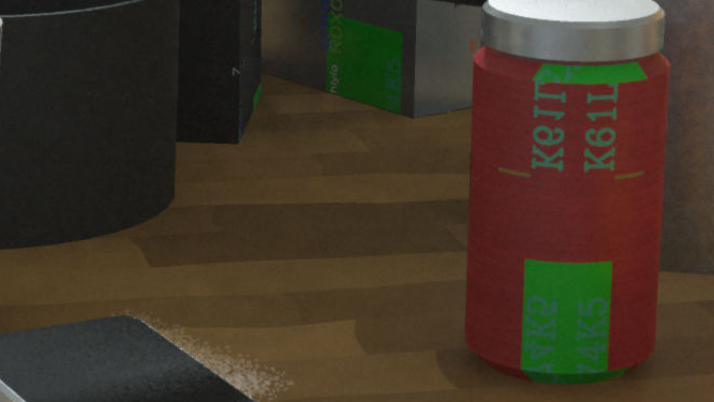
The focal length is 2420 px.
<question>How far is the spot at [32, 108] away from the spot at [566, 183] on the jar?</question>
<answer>Roughly 25 centimeters.</answer>
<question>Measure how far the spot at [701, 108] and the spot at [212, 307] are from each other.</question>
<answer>Around 20 centimeters, point to point.</answer>
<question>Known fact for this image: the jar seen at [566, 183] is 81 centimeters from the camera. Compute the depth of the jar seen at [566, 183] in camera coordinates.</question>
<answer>It's 81 centimeters away.</answer>
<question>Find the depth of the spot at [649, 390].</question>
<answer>83 centimeters.</answer>
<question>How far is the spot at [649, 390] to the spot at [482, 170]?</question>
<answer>9 centimeters</answer>
